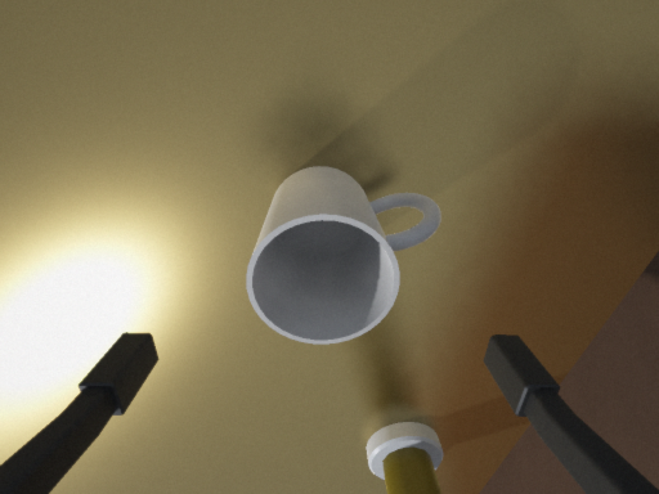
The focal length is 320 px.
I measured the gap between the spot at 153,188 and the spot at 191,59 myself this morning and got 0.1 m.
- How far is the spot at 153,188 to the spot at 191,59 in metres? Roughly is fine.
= 0.1
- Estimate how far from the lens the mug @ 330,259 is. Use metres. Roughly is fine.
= 0.28
